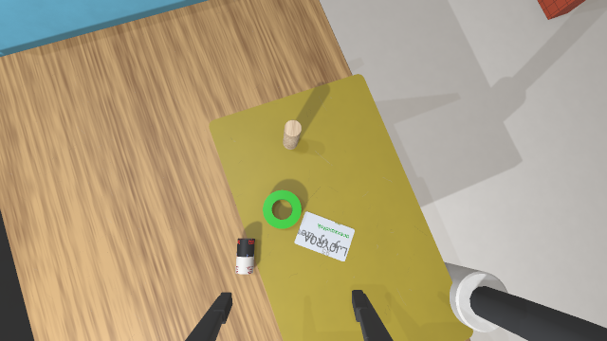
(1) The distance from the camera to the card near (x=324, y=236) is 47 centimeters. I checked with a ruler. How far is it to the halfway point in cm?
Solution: 23.5 centimeters
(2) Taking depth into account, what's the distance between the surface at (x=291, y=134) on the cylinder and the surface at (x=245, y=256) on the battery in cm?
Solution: approximately 19 centimeters
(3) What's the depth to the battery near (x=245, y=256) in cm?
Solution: approximately 42.9 centimeters
